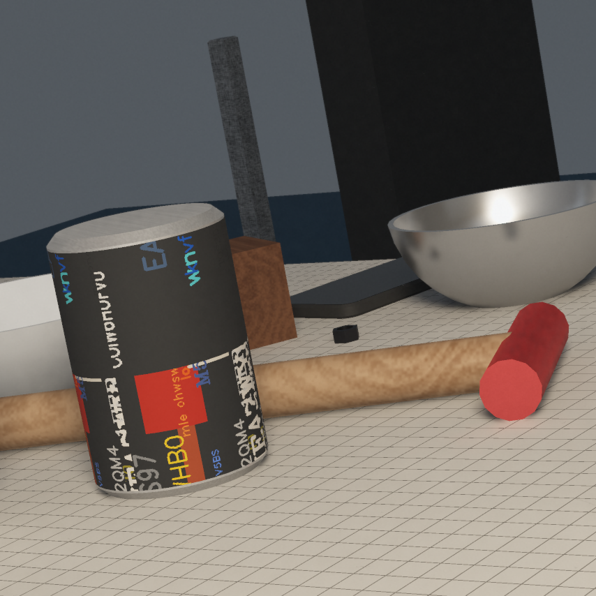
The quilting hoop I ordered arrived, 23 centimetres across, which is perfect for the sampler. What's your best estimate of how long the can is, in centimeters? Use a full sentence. The overall length of the can works out to 12.1 centimetres.
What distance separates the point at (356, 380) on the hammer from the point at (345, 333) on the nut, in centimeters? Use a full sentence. The point at (356, 380) on the hammer and the point at (345, 333) on the nut are 16 centimetres apart.
